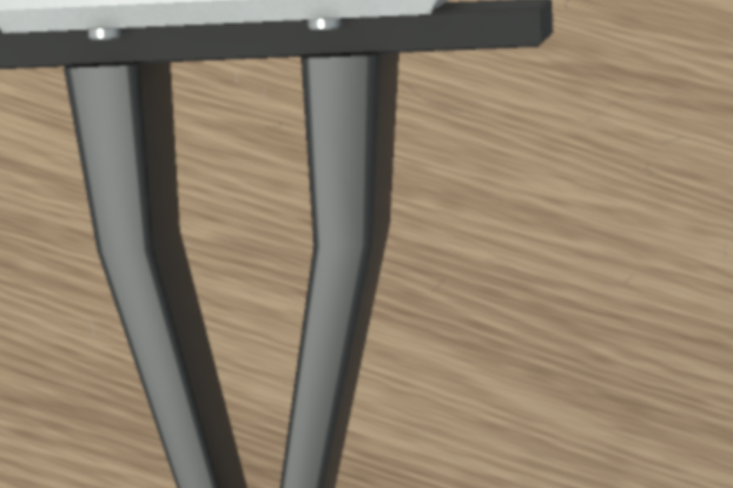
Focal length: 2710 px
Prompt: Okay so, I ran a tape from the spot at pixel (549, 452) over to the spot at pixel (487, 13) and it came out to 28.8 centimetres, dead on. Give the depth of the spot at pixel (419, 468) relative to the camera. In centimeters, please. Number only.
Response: 57.8

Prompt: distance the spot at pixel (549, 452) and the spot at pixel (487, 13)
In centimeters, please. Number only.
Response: 28.8

